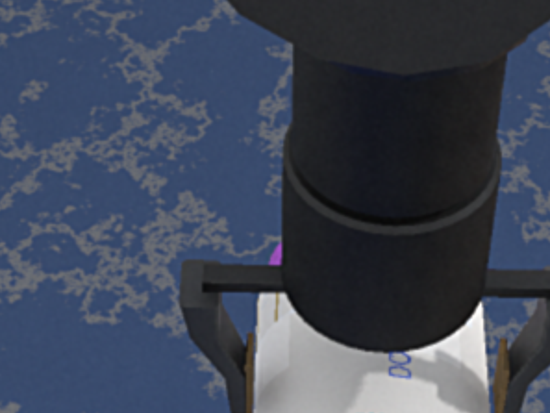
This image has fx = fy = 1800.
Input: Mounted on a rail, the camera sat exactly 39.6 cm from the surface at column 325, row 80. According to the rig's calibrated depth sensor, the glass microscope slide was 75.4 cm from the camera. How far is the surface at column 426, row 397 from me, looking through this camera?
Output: The distance between the lens and the surface at column 426, row 397 is 48.8 cm.
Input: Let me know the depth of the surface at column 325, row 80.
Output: Along the camera's viewing axis, the surface at column 325, row 80 is 39.6 cm out.
